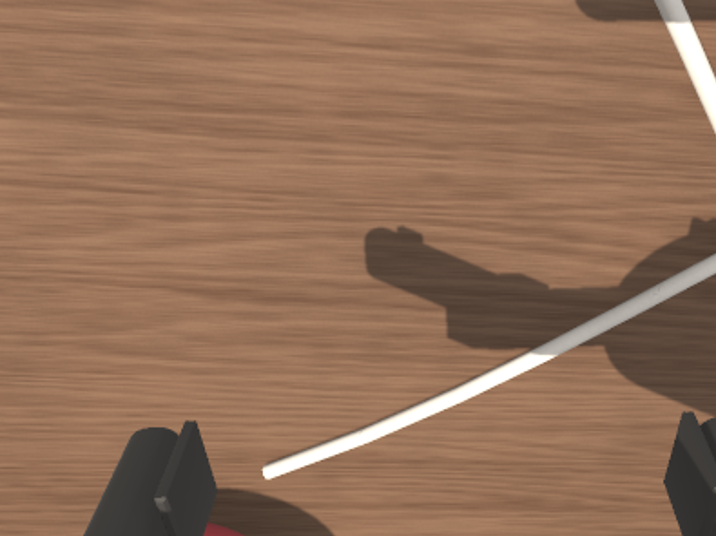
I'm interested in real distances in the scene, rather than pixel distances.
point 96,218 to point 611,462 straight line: 0.179 m
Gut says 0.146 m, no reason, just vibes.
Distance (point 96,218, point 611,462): 0.179 m
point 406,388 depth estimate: 0.211 m
